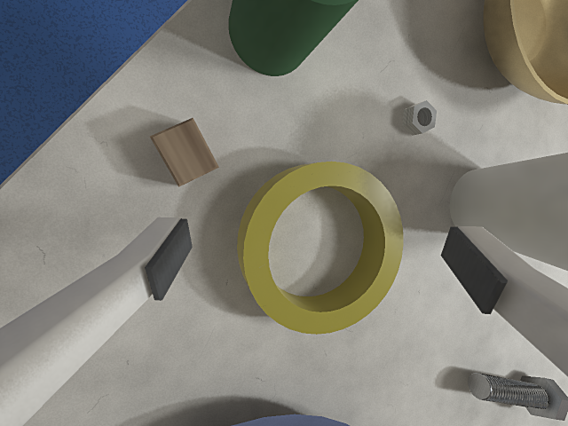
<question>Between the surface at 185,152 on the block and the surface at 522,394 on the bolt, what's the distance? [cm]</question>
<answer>32 cm</answer>
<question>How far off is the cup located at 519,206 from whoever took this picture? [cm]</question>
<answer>17 cm</answer>
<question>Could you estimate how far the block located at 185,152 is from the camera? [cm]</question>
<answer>14 cm</answer>
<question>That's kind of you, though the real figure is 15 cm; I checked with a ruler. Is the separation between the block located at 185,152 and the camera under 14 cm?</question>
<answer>No</answer>
